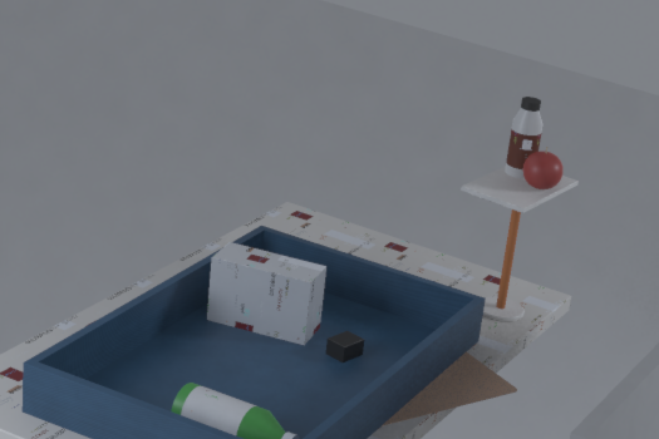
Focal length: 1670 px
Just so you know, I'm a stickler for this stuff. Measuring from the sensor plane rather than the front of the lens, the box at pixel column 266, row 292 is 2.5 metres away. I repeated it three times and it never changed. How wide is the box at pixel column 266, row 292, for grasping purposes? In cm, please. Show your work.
Depth = 250.0 cm, as given
Endpoints: (256, 331), (275, 253)
Size in the image = sqrt((275 - 256)^2 + (331 - 253)^2) = 80 px
Physical size = depth * size in the image / focal length = 250.0 * 80 / 1670 = 12.0 cm
